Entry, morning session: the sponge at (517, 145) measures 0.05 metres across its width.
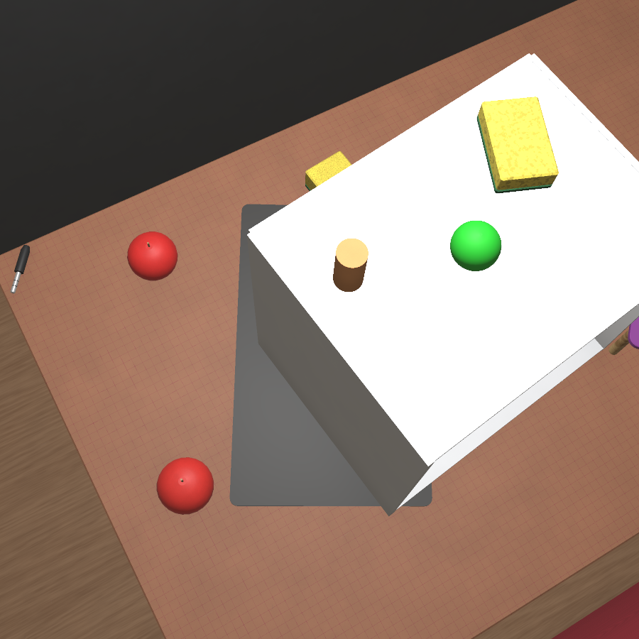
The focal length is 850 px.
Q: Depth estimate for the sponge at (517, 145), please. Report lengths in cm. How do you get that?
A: True span = 5.0 cm (given)
Edges: (485, 152), (548, 136)
Apparent span = √((548 − 485)² + (152 − 136)²) = 65 px
Depth = focal length × true span ÷ apparent span = 850 × 5.0 ÷ 65 = 65.4 cm
